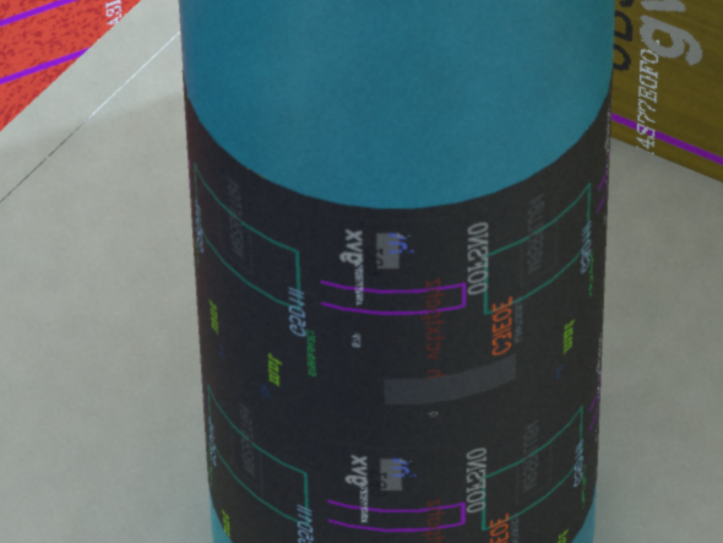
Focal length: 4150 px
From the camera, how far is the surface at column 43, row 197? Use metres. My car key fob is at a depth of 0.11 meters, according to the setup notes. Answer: Maybe 0.807 meters.
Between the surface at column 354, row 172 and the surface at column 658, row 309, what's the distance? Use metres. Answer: Roughly 0.159 meters.
